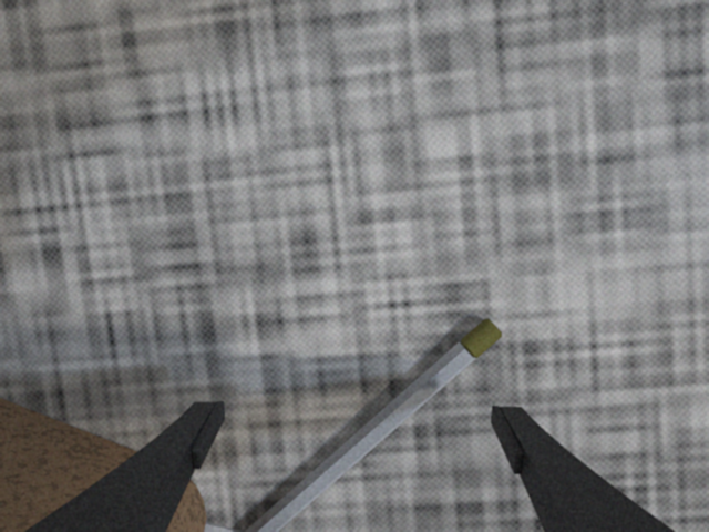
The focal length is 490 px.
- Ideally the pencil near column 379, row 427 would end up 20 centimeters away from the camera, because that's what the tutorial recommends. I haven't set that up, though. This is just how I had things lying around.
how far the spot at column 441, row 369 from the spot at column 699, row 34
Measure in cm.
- Close to 13.8 centimeters.
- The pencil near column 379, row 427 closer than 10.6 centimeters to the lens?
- no
